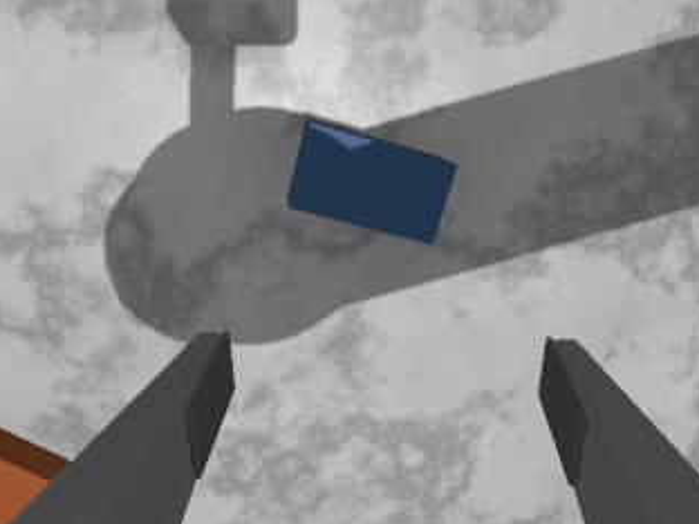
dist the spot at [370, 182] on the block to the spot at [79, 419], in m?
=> 0.167
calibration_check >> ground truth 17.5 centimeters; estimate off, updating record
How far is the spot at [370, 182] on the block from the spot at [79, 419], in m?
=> 0.175
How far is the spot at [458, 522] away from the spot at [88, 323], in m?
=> 0.211
